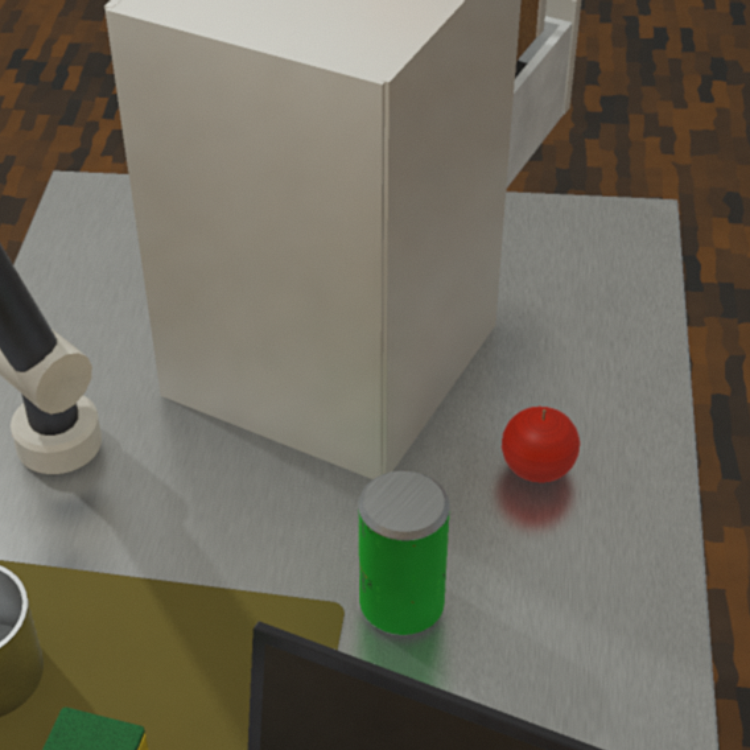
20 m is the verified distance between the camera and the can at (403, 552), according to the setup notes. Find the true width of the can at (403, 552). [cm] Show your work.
20 m can't be right, so I'll go by the picture.
Depth ≈ 107.5 cm
Endpoints: (359, 553), (446, 553)
Size in pixels = 446 − 359 = 87 px
Focal length ≈ 1470 px
True size = depth × size in pixels / focal length = 107.5 × 87 / 1470 = 6.4 cm
